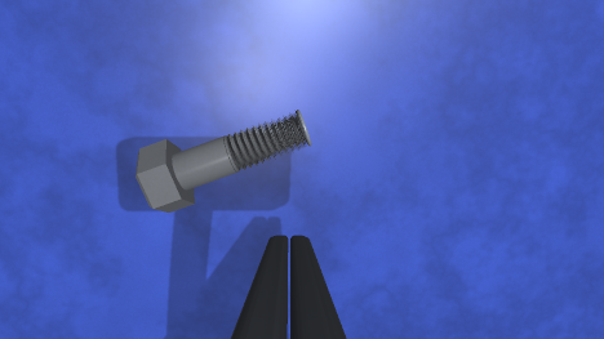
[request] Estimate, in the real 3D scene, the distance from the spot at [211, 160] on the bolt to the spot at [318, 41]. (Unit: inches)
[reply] 2.6 inches.
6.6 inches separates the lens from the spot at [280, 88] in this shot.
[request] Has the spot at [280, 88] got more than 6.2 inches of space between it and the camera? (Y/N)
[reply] Y.
